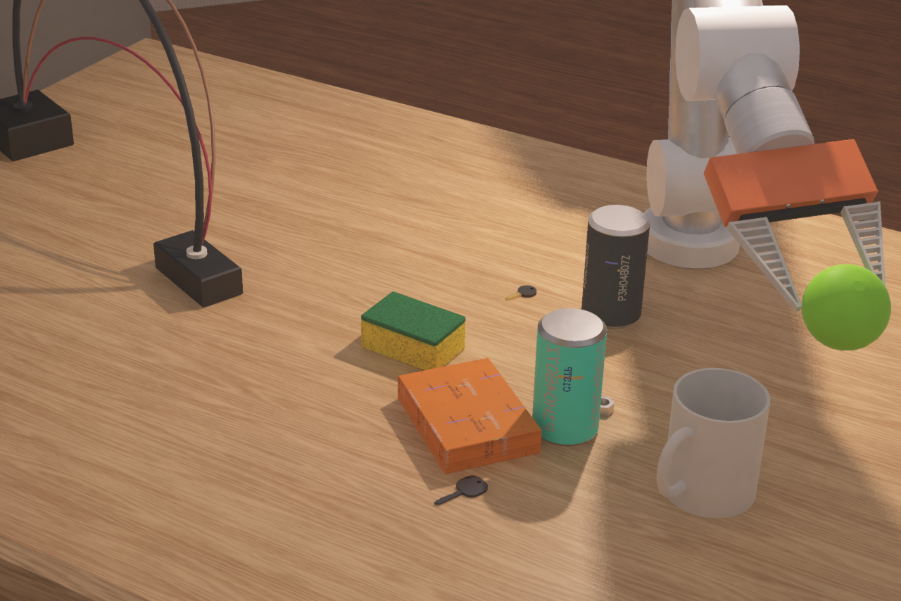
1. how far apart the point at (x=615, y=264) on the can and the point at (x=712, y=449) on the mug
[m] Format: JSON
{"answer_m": 0.32}
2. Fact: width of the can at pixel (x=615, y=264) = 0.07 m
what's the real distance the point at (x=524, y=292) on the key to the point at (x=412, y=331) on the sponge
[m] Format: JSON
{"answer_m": 0.21}
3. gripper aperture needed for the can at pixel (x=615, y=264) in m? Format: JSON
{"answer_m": 0.07}
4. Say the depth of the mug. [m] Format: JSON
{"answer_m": 1.54}
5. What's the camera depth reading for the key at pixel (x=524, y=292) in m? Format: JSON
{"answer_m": 1.94}
